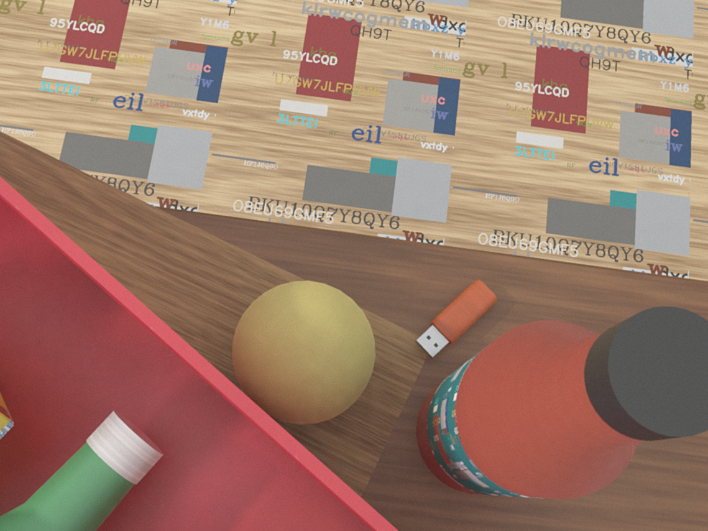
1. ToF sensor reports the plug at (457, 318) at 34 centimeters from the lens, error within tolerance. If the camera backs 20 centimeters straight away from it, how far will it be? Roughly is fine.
54 centimeters
